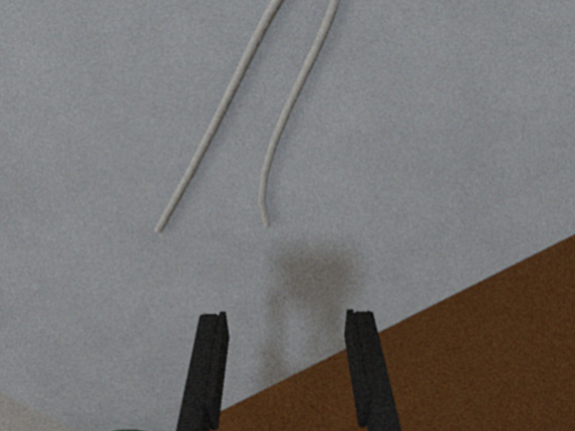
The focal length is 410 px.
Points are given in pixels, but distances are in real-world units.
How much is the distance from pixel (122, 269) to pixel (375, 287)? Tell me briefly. Straight line: 7.5 inches.
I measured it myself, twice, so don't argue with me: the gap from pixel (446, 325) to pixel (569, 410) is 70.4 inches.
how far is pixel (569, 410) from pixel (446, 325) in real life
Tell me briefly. I'll go with the given 70.4 inches.
